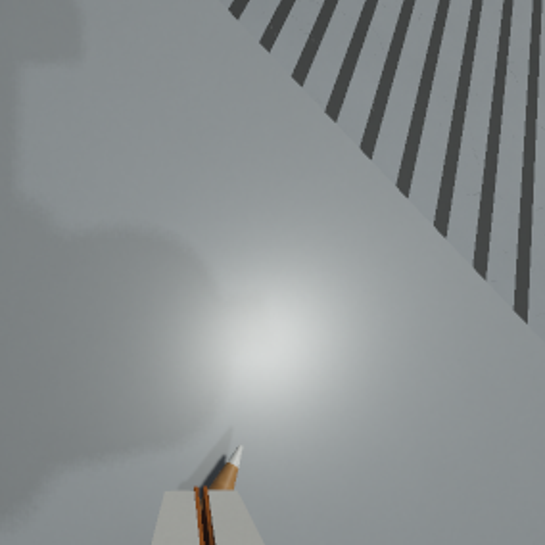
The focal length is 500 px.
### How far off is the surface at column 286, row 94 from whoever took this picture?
Somewhere near 25.9 centimetres.

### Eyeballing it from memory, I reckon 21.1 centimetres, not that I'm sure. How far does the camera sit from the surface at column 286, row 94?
About 25.9 centimetres from the camera.

